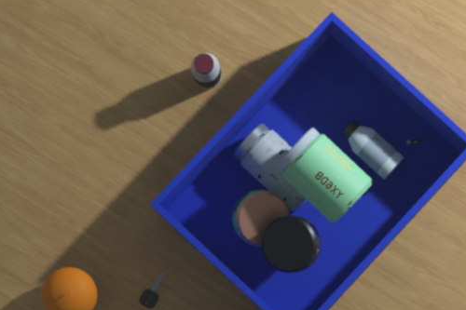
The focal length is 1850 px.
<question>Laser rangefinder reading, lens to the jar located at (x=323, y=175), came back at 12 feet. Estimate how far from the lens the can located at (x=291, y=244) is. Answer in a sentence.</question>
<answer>The camera is 12.1 feet from the can located at (x=291, y=244).</answer>
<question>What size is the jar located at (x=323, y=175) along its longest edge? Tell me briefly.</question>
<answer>0.5 feet end to end.</answer>
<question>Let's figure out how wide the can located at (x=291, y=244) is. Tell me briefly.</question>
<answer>0.4 feet wide.</answer>
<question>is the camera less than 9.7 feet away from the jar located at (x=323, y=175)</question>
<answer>No</answer>
